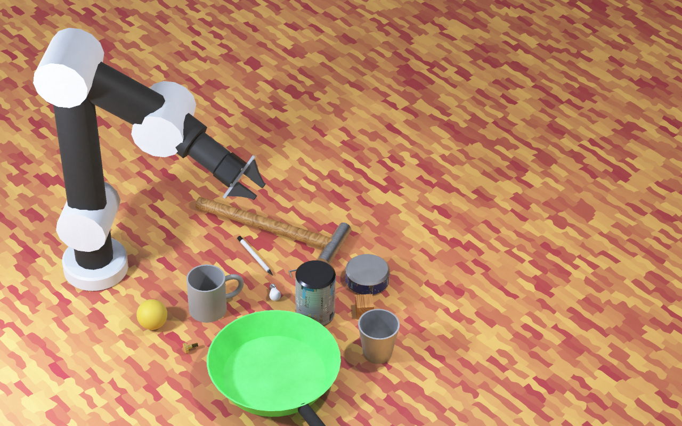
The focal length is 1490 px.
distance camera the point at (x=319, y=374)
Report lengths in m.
2.7 metres
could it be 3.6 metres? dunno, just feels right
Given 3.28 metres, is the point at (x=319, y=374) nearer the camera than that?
yes
